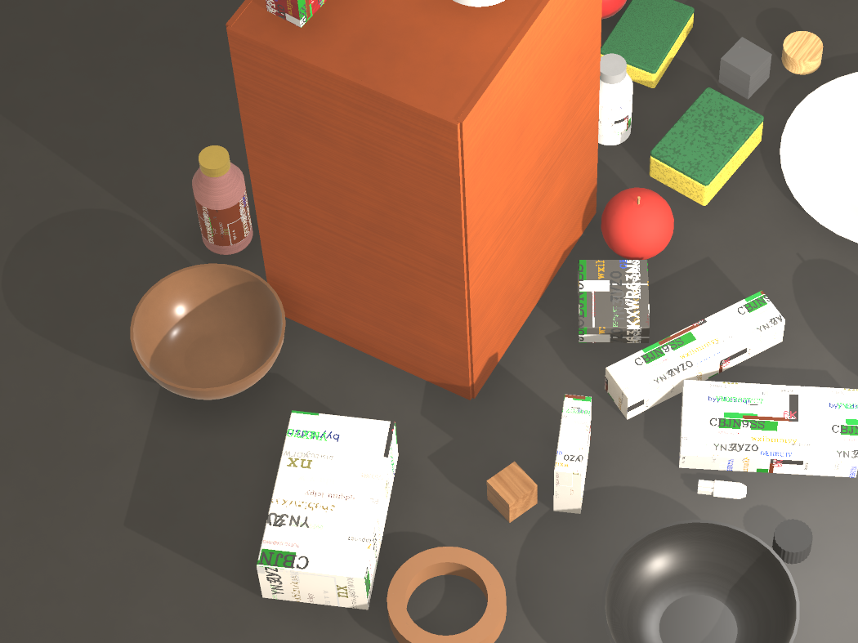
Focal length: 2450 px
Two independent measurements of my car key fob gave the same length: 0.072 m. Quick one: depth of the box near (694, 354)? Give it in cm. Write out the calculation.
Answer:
True span ≈ 18.8 cm
Edge pixels: (610, 396), (778, 312)
Span in pixels = √((778 − 610)² + (396 − 312)²) = 188 px
Distance = focal length × true span / span in pixels = 2450 × 18.8 / 188 = 245.0 cm
